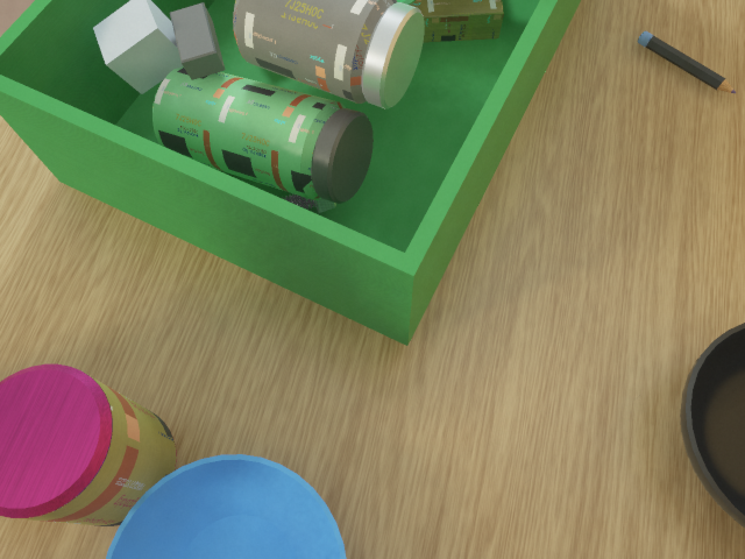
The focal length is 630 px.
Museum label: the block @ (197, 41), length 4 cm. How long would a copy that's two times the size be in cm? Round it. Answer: 8 cm
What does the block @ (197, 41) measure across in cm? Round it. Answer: 2 cm
